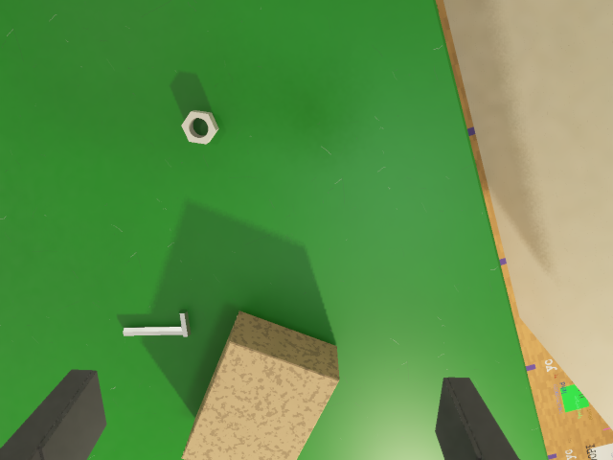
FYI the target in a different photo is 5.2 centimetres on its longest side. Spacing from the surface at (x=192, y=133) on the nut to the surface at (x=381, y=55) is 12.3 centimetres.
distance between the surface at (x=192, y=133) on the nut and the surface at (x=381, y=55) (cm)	12.3
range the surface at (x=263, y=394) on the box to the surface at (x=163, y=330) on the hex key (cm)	8.9
